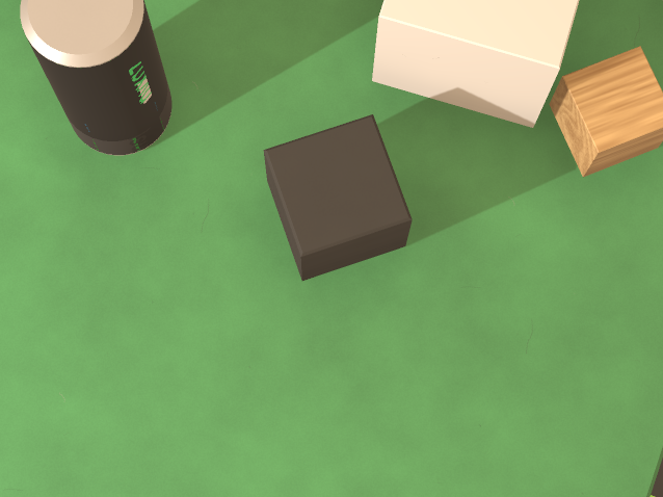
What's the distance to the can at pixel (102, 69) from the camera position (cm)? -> 62.8 centimetres
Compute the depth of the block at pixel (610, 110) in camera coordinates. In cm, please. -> 71.2 centimetres
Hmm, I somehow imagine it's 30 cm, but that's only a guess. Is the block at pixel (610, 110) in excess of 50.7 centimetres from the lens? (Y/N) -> Y
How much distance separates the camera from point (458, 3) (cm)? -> 67.7 centimetres
